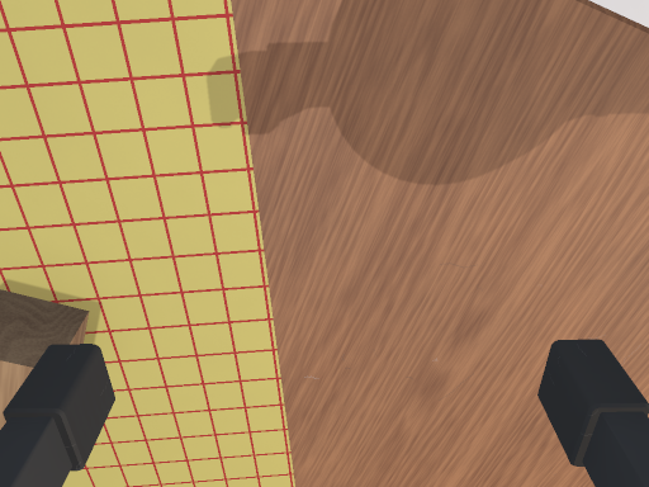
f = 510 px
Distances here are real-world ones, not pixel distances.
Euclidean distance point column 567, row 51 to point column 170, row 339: 8 inches.
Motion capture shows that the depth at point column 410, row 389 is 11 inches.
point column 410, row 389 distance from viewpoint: 11 inches.
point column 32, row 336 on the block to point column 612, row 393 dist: 9 inches.
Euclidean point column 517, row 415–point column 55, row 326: 10 inches.
